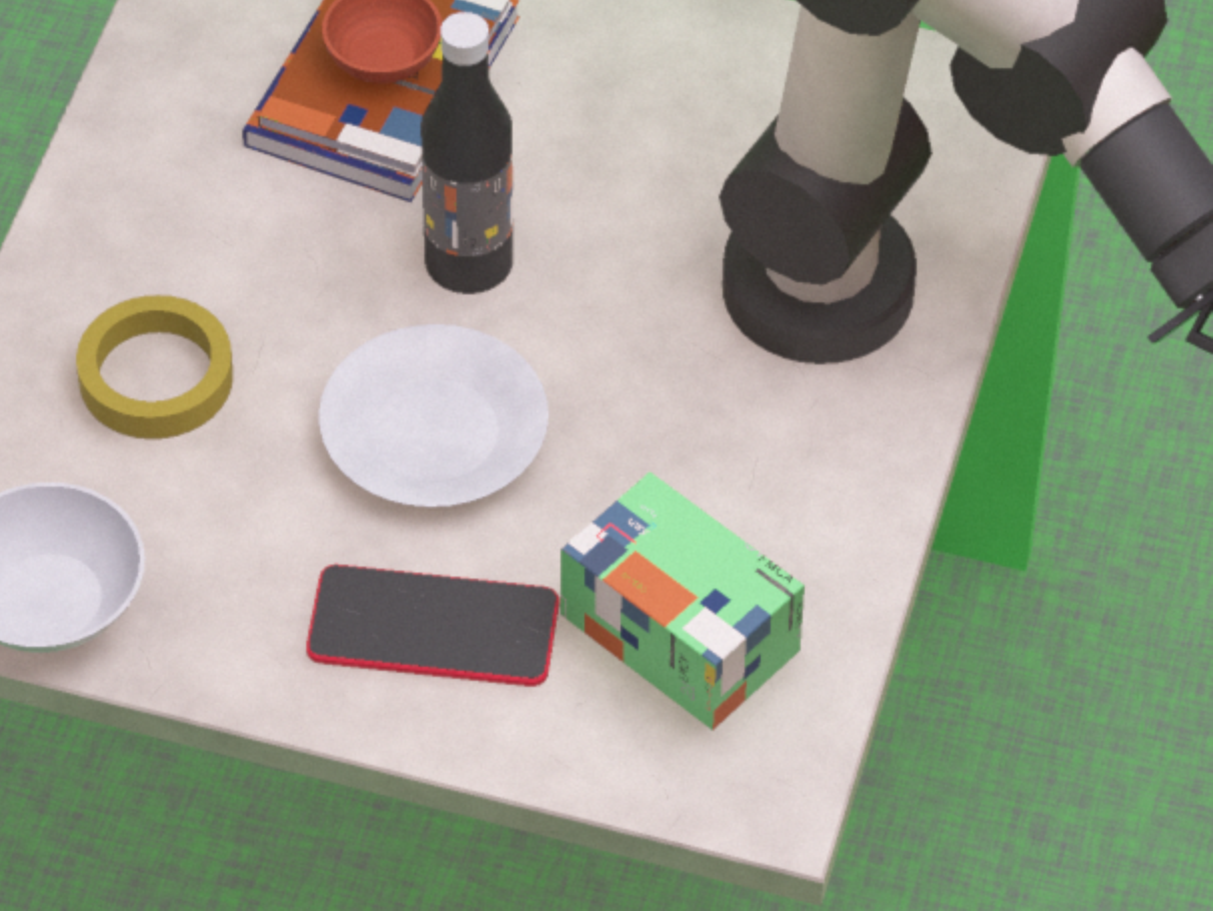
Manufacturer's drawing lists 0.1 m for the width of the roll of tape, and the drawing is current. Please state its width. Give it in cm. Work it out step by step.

True span = 10.0 cm (your figure)
No estimate is needed, so the answer is 10.0 cm.
